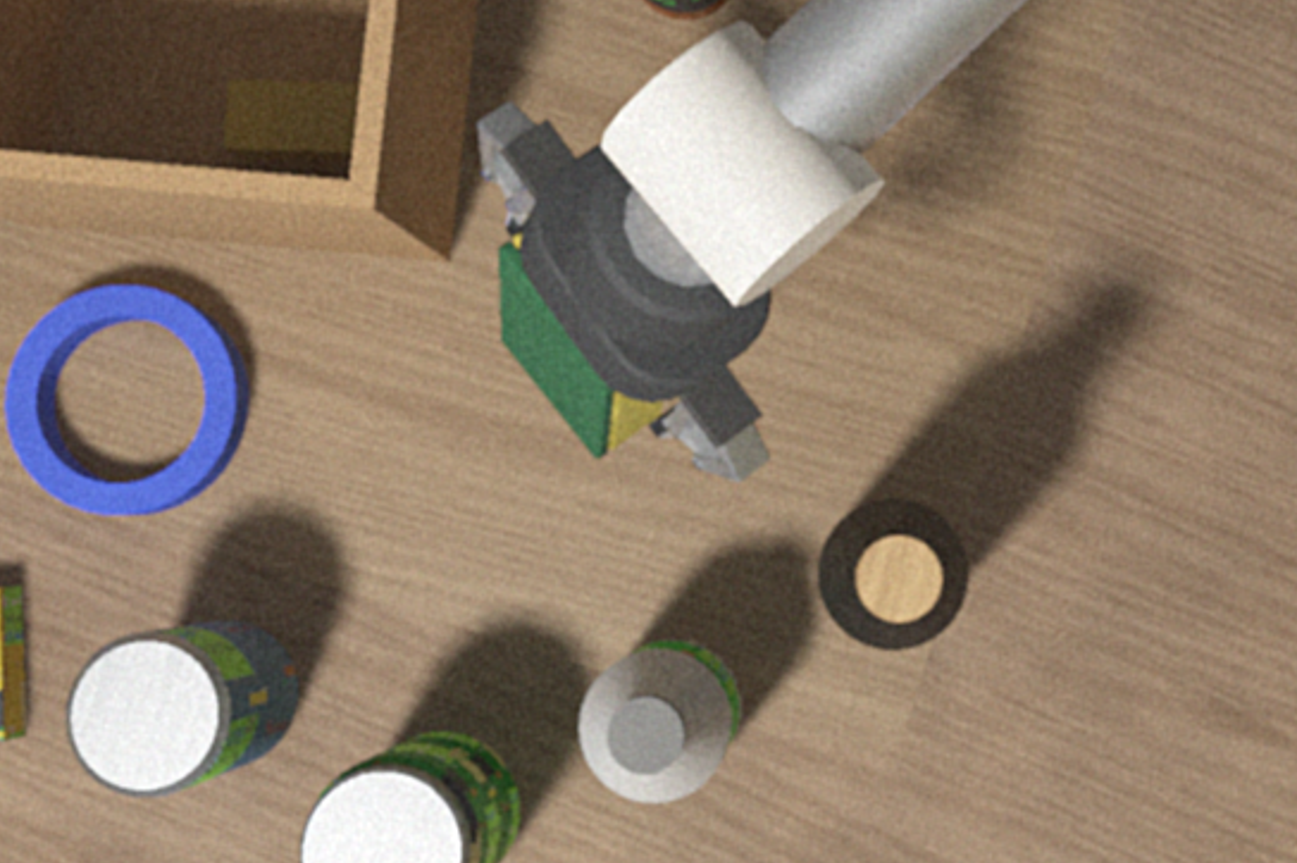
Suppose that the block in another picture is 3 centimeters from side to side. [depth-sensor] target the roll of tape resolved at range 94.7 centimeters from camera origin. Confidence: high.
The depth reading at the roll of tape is 94.7 centimeters.
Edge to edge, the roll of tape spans 10.1 centimeters.
